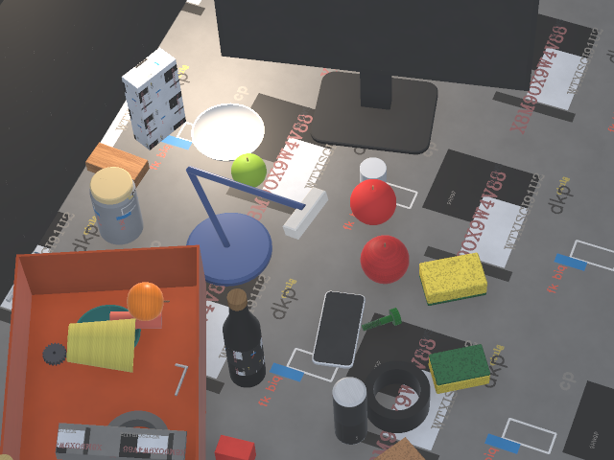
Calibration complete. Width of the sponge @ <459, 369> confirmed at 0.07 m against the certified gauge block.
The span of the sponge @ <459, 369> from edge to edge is 0.07 m.
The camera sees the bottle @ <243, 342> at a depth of 2.64 m.
